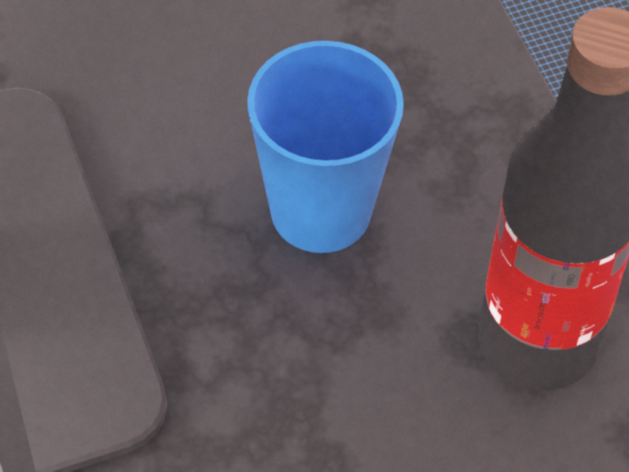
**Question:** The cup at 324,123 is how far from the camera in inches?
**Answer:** 36.8

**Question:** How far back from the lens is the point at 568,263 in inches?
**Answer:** 31.5

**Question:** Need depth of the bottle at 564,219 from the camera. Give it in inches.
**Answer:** 30.6

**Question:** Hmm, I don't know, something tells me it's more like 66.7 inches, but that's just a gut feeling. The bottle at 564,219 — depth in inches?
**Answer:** 30.6

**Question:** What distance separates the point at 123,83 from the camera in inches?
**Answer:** 39.1

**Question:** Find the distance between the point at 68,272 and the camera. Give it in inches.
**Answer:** 36.1

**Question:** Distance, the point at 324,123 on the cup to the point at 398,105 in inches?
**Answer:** 2.7

